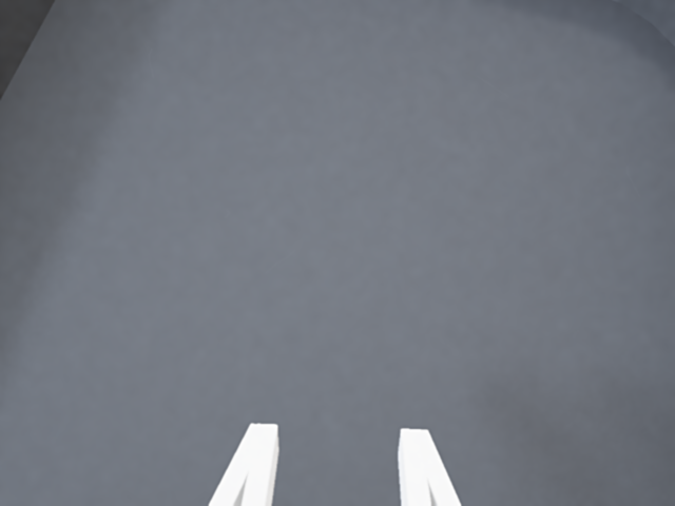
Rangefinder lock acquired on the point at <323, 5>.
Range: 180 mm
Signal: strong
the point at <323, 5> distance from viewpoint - 180 mm
